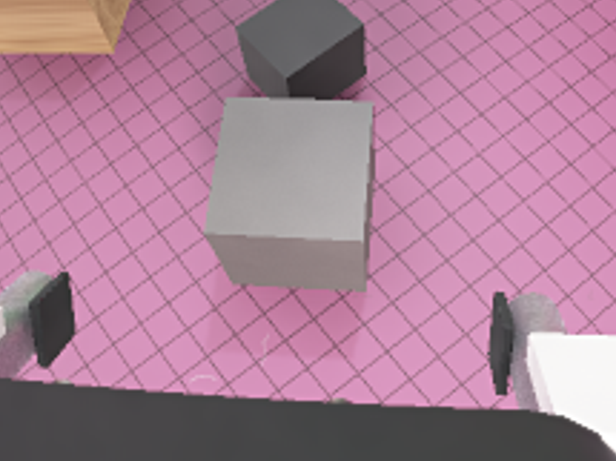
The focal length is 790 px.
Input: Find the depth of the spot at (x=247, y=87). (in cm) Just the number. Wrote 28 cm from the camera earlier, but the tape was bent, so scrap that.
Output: 29
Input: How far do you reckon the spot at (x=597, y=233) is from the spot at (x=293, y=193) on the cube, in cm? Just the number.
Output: 10.8
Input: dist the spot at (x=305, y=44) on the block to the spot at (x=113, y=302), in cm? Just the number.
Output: 10.7
